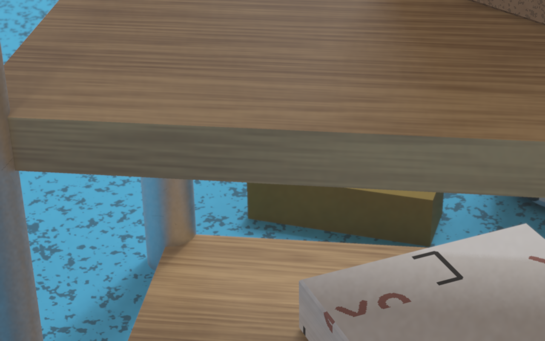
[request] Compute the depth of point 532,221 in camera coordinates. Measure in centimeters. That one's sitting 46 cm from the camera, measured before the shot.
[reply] 46
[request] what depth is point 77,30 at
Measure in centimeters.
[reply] 27
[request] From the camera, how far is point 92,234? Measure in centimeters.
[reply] 46
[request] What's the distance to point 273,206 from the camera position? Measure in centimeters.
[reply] 46
